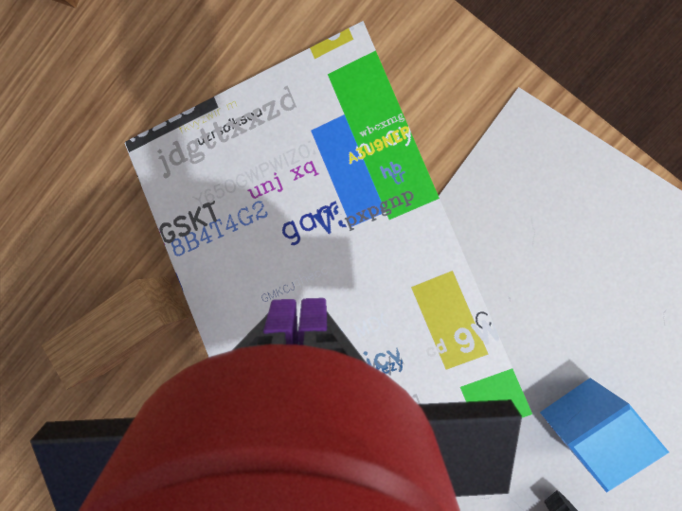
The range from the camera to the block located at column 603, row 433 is 170 millimetres.
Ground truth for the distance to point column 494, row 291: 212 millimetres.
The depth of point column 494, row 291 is 212 millimetres.
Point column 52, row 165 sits 252 millimetres from the camera.
